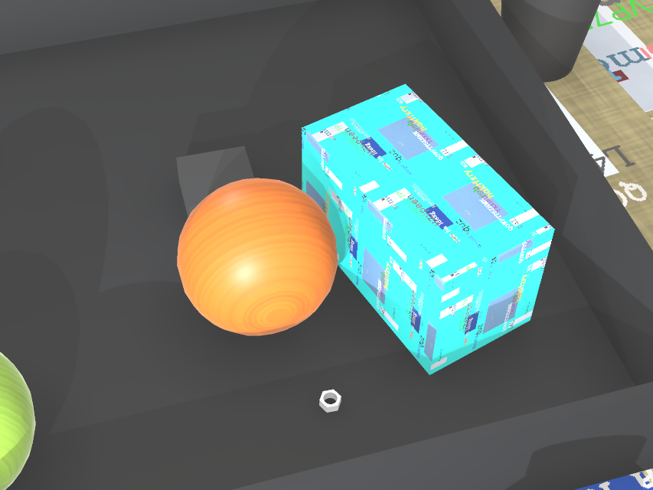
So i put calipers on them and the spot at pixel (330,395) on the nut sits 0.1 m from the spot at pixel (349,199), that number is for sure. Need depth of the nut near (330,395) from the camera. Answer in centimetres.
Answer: The camera is 55 cm from the nut near (330,395).
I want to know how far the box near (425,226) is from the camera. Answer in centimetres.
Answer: 52.8 cm.
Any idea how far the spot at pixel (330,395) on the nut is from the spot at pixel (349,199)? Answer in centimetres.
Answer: The answer is 10 cm.
